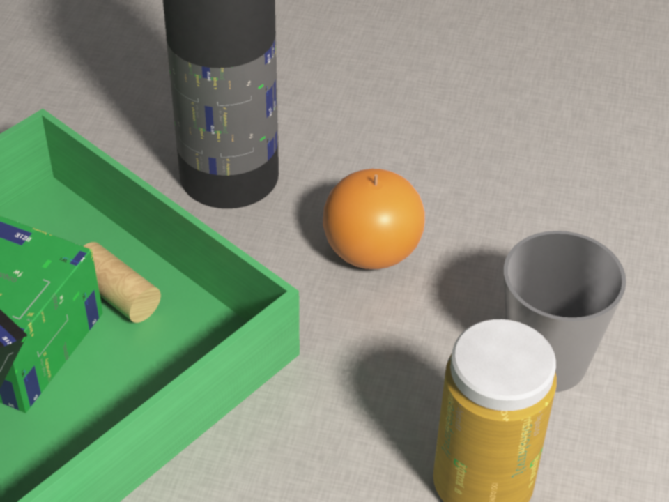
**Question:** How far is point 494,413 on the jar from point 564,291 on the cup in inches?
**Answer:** 8.3 inches

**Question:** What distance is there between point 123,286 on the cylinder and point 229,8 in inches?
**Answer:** 9.1 inches

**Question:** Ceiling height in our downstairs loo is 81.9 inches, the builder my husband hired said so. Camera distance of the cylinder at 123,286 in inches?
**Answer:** 41.5 inches

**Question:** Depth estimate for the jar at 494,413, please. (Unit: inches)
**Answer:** 33.8 inches

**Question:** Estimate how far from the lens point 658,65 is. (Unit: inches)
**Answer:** 51.4 inches

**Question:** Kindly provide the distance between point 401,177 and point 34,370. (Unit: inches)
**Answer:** 12.9 inches

